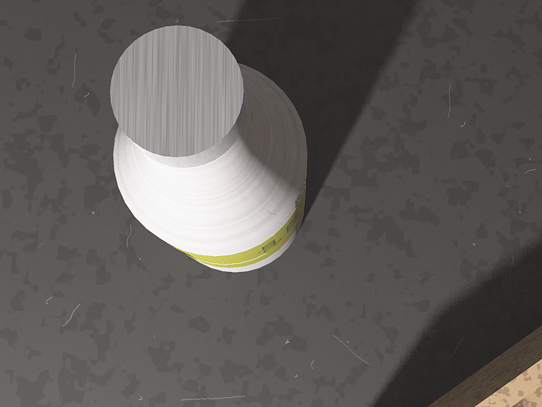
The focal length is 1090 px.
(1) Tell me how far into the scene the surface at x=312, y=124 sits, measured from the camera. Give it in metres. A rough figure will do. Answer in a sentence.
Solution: The distance from the camera to the surface at x=312, y=124 is 0.48 m.
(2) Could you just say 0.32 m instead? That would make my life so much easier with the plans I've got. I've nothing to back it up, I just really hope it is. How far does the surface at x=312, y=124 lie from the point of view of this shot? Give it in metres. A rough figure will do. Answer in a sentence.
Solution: The camera sees the surface at x=312, y=124 at a depth of 0.48 m.
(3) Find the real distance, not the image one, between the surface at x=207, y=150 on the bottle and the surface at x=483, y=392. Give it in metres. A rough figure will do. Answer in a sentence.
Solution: Measured point to point, the surface at x=207, y=150 on the bottle and the surface at x=483, y=392 are 0.2 m apart.
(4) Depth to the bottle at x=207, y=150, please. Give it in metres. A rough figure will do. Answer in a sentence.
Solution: The camera sees the bottle at x=207, y=150 at a depth of 0.24 m.
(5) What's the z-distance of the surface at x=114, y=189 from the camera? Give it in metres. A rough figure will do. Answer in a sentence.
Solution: The camera depth at the surface at x=114, y=189 is 0.48 m.
